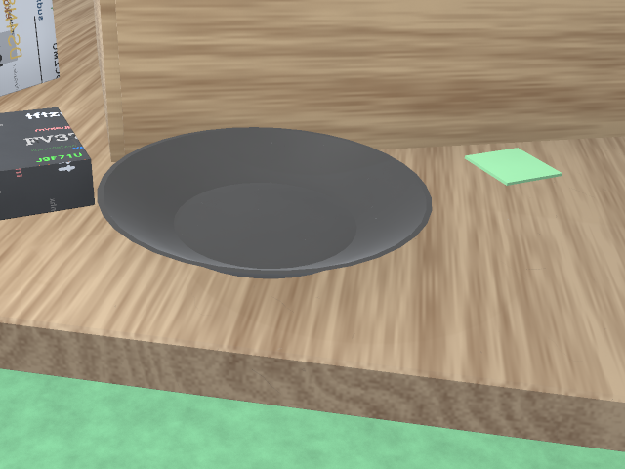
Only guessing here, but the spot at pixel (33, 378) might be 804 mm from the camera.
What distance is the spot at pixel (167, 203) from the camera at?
433 mm
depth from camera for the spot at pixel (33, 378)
1714 mm
